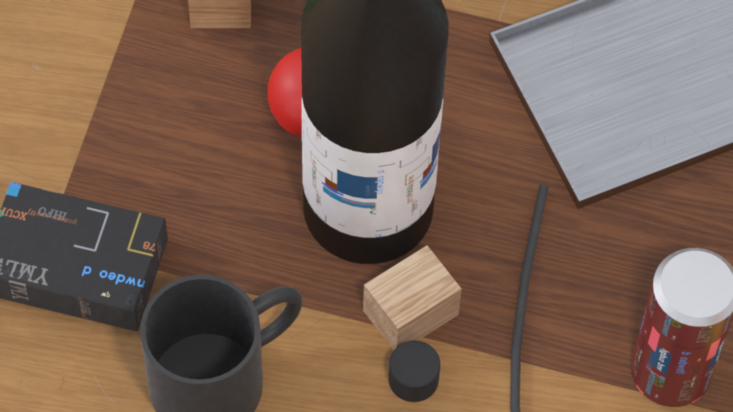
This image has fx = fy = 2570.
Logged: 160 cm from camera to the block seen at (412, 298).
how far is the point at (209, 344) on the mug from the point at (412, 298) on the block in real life roughly 13 cm
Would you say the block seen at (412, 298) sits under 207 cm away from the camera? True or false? true
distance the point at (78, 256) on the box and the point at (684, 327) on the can roughly 39 cm
